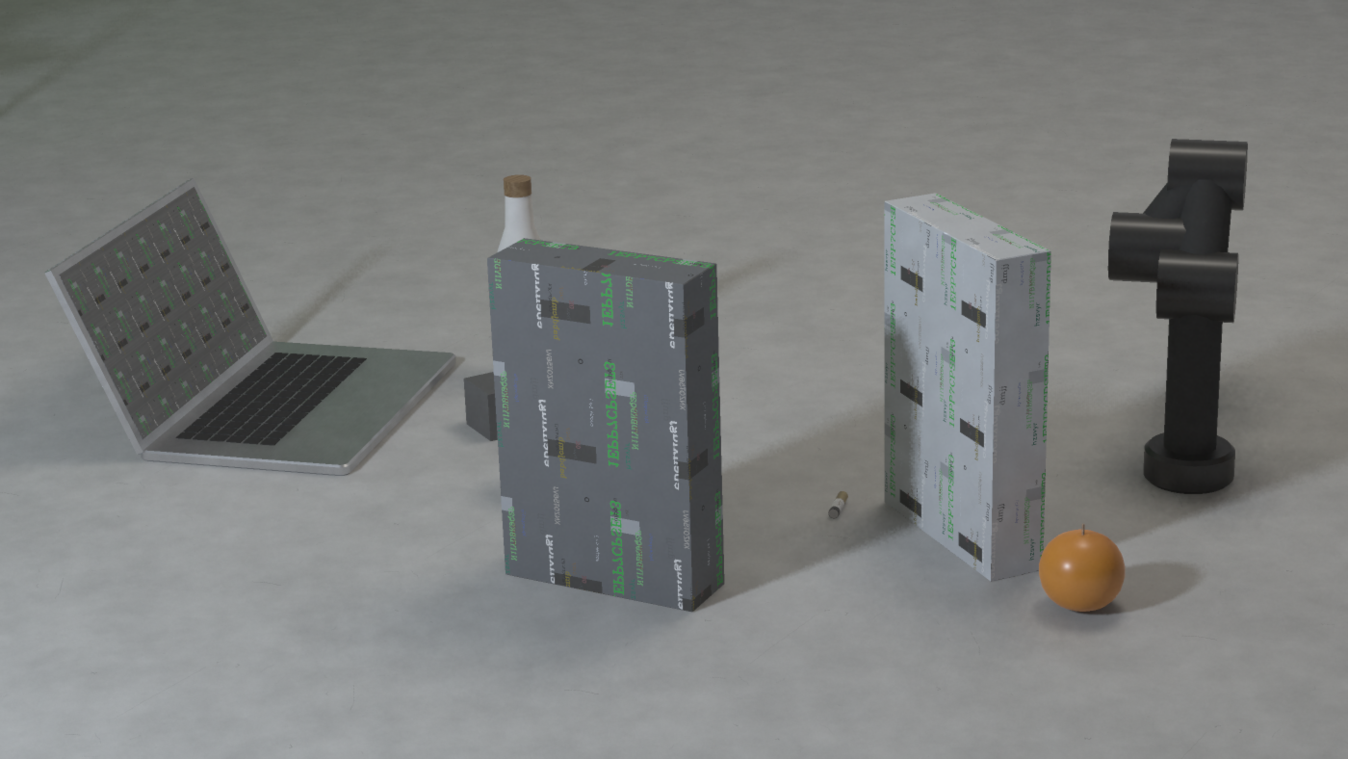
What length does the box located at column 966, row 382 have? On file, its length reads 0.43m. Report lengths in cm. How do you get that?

Physical size = 43.0 cm (from the question)
No estimate is needed, so the answer is 43.0 cm.
